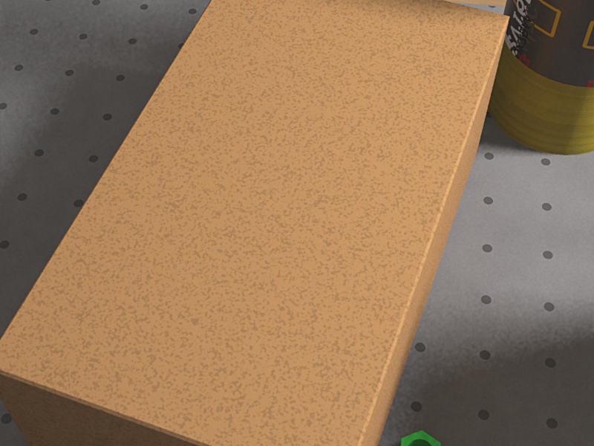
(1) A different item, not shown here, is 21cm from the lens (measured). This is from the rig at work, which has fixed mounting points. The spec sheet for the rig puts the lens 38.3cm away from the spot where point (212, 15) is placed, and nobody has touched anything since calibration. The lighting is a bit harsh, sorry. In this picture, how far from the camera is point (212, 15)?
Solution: 38.3cm.
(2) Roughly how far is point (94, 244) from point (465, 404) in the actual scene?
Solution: 16.2cm.
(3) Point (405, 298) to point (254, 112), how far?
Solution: 9.5cm.
